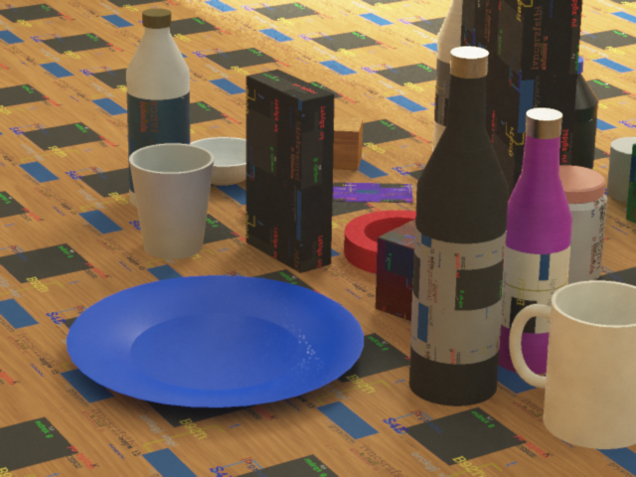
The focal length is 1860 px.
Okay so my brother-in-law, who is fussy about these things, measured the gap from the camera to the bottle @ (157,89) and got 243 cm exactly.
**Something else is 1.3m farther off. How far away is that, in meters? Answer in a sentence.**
That would be 3.73m.

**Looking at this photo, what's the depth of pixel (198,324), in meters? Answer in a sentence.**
It's 2.17m away.

